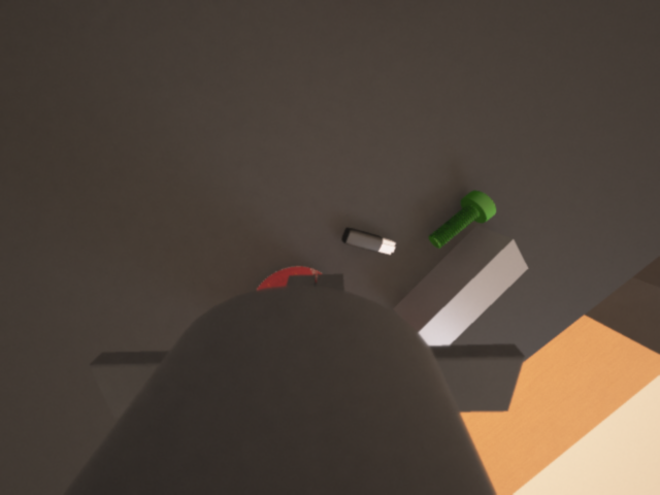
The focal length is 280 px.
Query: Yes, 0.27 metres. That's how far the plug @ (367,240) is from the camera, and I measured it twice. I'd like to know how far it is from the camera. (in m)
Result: It's 0.27 metres away.
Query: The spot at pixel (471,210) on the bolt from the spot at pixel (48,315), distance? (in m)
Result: I get 0.381 metres.
